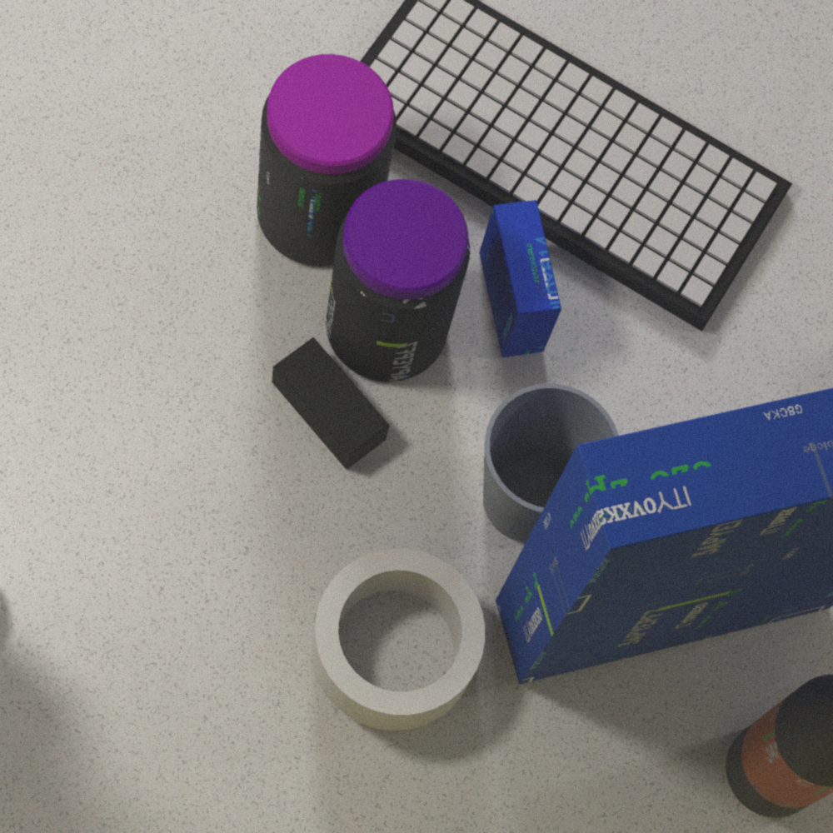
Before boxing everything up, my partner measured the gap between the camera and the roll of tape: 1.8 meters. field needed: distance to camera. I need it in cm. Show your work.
Distance from the camera = 180.0 cm, as given
Answer: 180.0 cm
